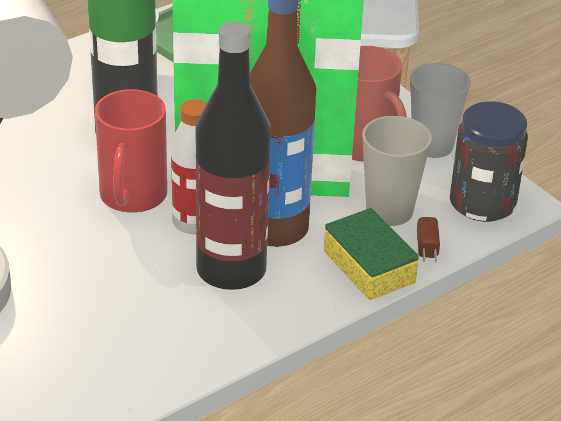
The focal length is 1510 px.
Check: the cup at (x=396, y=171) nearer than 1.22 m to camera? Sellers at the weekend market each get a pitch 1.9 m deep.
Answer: no
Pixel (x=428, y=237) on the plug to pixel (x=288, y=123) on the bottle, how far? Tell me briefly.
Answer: Estimated: 0.21 m.
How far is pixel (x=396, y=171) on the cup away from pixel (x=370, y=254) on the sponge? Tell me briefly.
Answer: About 0.1 m.
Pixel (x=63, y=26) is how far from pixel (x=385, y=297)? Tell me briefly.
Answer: ~2.22 m
